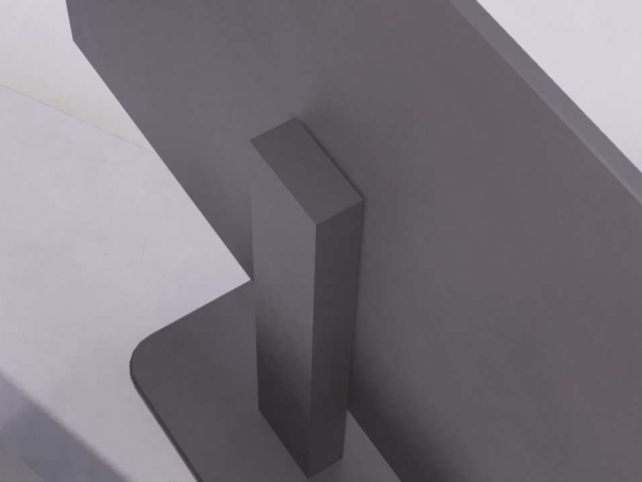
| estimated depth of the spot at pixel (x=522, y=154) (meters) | 0.488 |
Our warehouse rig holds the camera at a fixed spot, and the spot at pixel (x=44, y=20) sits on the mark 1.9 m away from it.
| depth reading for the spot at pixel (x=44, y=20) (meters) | 1.9 |
